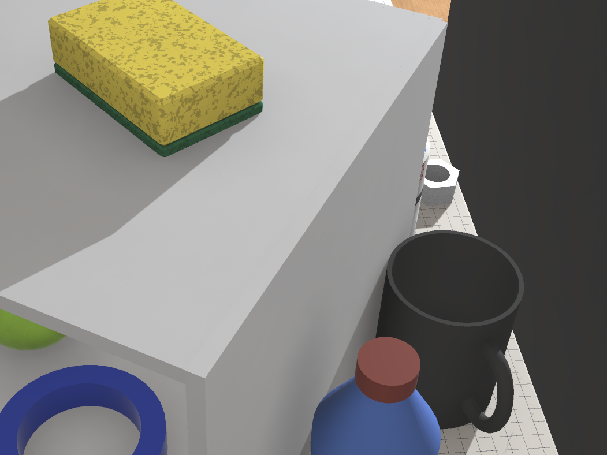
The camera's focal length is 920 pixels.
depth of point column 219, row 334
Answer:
Point column 219, row 334 sits 14 in from the camera.
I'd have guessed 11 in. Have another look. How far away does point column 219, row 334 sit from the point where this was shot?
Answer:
Point column 219, row 334 is at a depth of 14 in.
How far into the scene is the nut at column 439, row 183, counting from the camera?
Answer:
The nut at column 439, row 183 sits 31 in from the camera.
